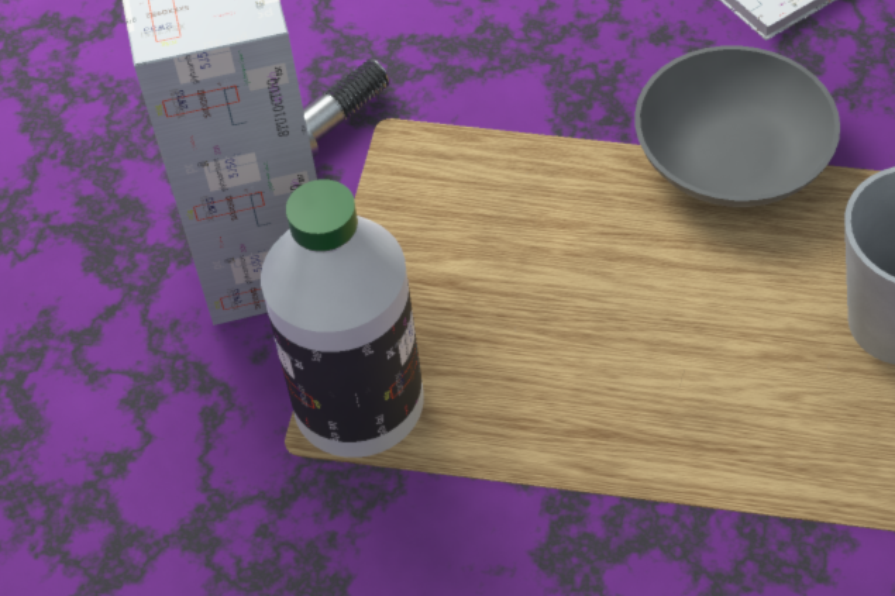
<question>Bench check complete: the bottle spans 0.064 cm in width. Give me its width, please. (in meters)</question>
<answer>About 0.064 m, going by the photo. Is 0.064 cm a typo?</answer>
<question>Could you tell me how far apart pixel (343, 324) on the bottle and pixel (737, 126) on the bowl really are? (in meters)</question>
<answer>It's about 0.309 m.</answer>
